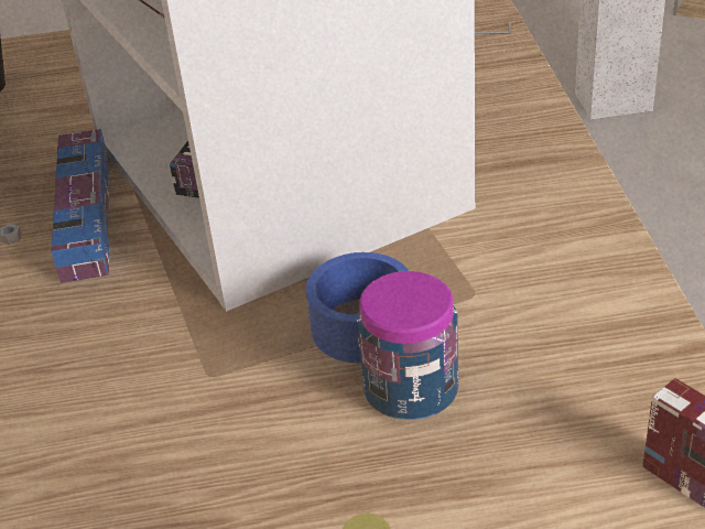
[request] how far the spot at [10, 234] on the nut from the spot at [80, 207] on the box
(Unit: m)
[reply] 0.084 m
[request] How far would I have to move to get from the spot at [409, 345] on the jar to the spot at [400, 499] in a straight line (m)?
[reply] 0.116 m
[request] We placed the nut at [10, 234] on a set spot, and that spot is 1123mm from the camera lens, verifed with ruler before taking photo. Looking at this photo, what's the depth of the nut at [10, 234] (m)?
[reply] 1.123 m
